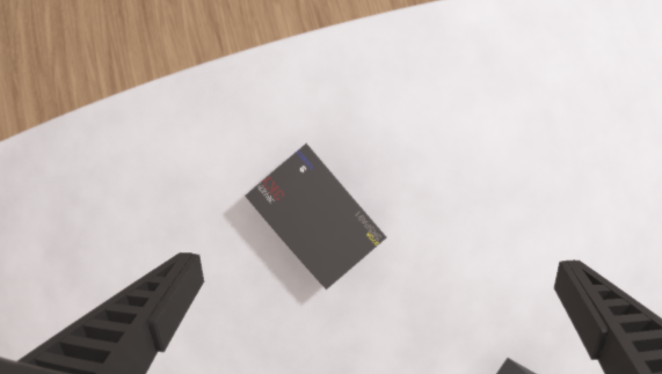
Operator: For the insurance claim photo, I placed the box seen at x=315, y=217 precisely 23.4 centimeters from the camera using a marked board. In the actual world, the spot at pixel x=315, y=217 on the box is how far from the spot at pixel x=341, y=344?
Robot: 7.4 centimeters.
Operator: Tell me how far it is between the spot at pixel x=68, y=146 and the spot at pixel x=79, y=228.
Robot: 4.7 centimeters.
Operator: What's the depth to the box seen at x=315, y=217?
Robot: 23.4 centimeters.
